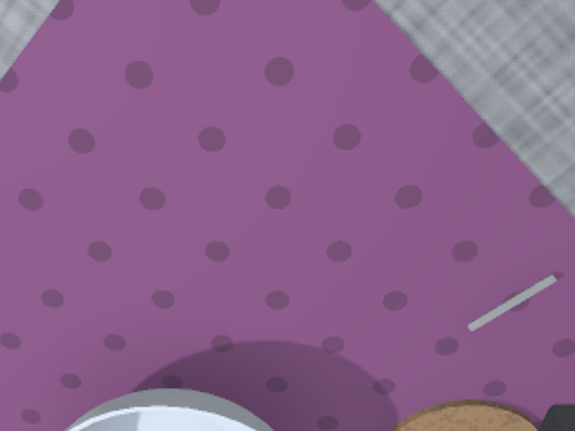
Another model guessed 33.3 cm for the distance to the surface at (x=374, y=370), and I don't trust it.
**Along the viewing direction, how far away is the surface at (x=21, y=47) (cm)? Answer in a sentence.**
Its depth is about 23.8 centimeters.

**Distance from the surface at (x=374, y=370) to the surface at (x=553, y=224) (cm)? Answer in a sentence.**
It's about 11.4 centimeters.

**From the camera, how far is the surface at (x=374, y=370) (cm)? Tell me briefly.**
32.9 centimeters or so.

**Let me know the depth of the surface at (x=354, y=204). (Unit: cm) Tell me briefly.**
27.9 centimeters, roughly.

